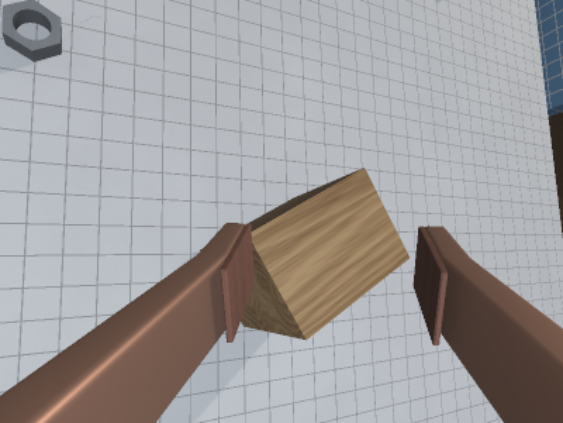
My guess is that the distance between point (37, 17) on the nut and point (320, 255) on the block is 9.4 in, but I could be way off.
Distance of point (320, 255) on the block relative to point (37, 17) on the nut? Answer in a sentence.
From point (37, 17) on the nut to point (320, 255) on the block it is 6.1 in.

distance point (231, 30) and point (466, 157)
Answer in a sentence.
A string stretched from point (231, 30) to point (466, 157) would measure 7.1 in.

